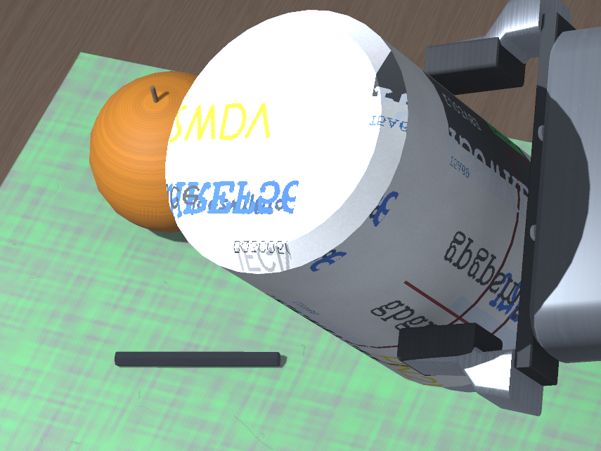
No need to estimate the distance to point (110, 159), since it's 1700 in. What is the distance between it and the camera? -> That 1700 in doesn't fit this picture. I'd estimate 54.6 in.
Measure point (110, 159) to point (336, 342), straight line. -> 5.7 in
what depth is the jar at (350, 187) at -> 33.5 in
